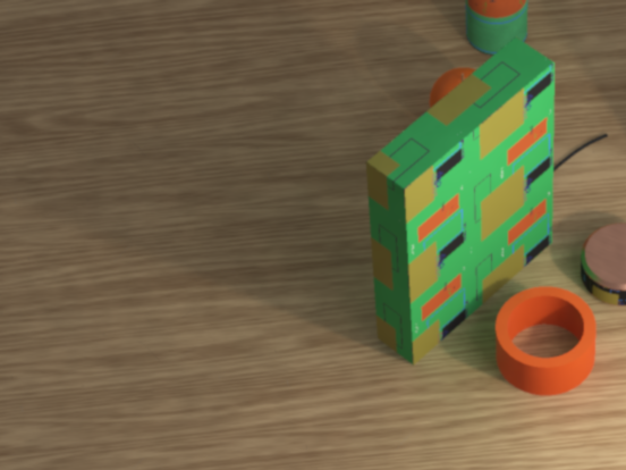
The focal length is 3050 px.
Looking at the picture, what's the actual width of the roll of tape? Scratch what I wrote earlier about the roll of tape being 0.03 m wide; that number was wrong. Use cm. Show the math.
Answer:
Distance ~ 299.2 cm
Edge pixels: (496, 341), (594, 341)
Size in pixels = 594 - 496 = 98 px
True size = distance * size in pixels / focal length = 299.2 * 98 / 3050 = 9.6 cm
